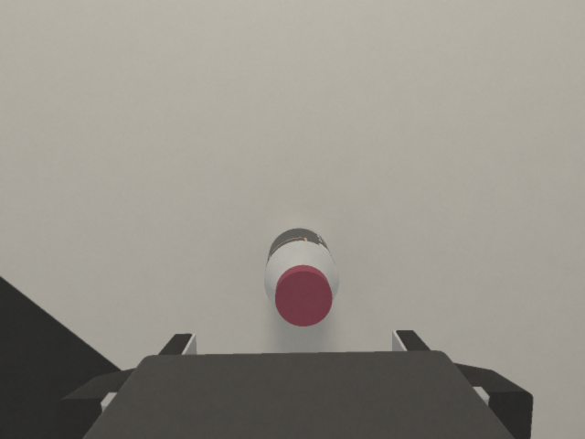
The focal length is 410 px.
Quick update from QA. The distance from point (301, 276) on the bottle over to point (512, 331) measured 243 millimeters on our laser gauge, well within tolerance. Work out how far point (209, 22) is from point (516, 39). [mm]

250 millimeters.

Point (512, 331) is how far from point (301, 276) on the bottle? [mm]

243 millimeters.

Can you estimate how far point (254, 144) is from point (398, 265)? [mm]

163 millimeters.

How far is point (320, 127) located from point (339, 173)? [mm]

41 millimeters.

